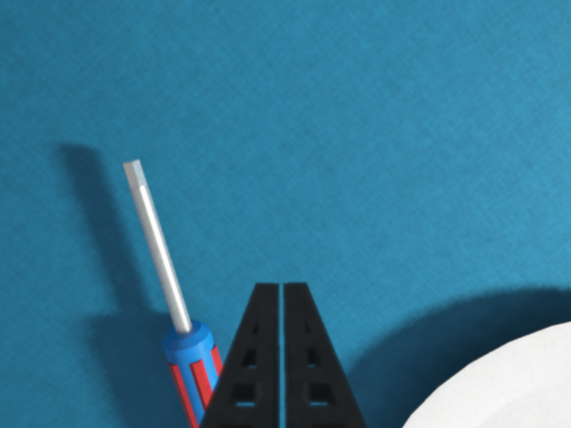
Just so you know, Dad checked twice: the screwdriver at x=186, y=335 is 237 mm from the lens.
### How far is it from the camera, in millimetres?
237

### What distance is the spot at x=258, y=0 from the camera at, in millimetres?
203

